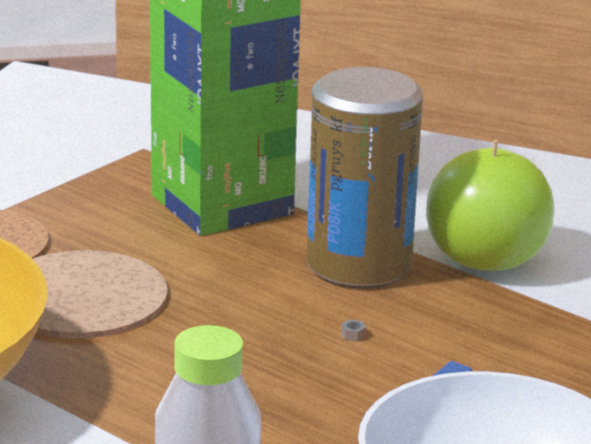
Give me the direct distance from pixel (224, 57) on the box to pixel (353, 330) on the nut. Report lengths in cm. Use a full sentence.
As the crow flies, pixel (224, 57) on the box to pixel (353, 330) on the nut is 19.5 cm.
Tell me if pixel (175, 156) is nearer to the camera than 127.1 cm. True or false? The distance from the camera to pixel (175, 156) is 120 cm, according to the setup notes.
true
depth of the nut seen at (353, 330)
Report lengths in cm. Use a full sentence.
Seen from the camera, the nut seen at (353, 330) lies at a depth of 107.6 cm.
